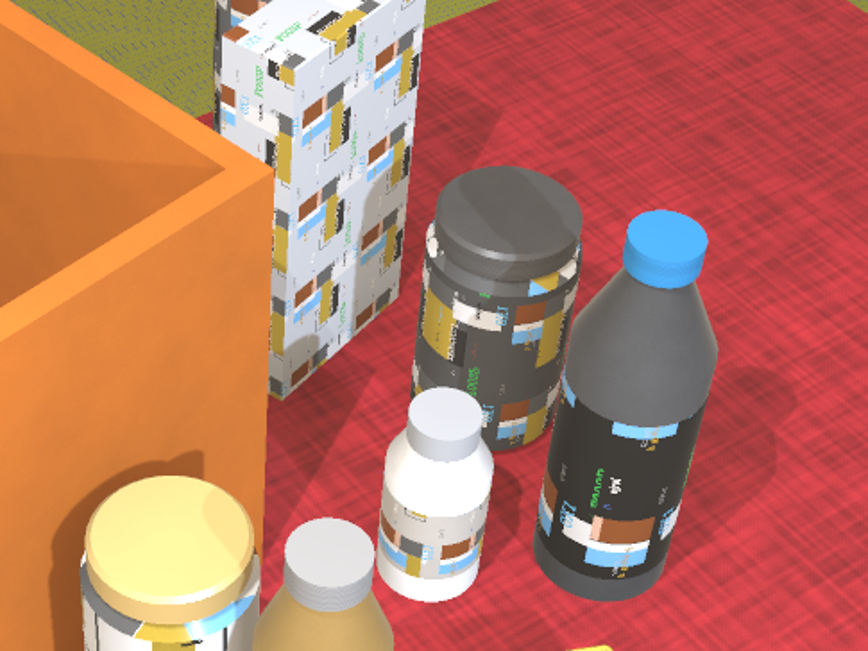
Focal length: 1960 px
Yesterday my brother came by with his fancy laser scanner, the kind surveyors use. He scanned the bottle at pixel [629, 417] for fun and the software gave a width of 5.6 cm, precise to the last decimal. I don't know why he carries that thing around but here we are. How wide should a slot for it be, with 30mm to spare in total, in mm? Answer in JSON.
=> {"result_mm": 86}
